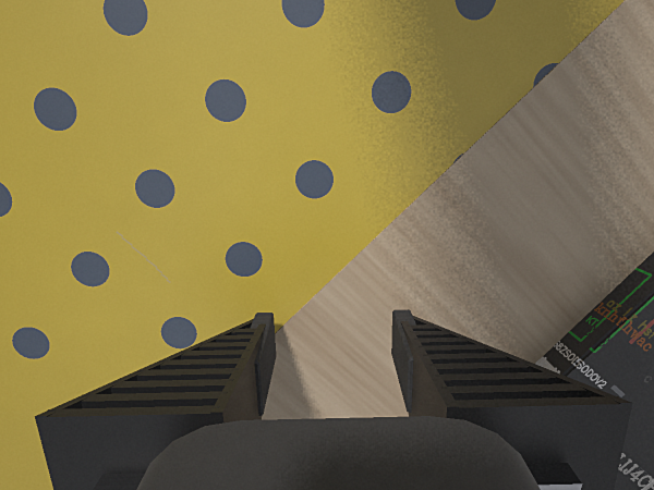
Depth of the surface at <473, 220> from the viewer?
14.1 cm
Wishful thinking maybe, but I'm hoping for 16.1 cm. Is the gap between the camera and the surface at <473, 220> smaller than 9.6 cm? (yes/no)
no
